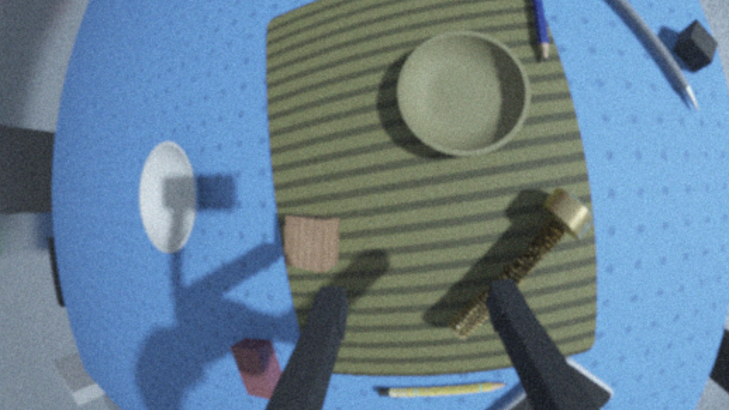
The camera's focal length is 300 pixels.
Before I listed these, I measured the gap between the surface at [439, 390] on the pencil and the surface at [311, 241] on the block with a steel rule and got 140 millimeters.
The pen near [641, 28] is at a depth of 119 millimeters.
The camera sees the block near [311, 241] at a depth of 183 millimeters.
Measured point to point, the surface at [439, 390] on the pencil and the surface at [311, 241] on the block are 140 millimeters apart.
